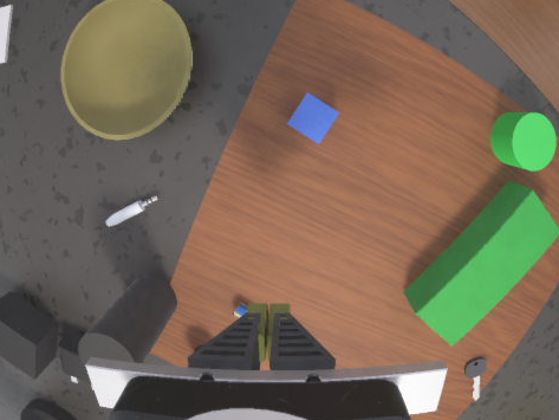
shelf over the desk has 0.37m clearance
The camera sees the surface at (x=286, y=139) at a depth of 0.22m.
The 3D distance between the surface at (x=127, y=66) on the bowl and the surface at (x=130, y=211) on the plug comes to 0.1m.
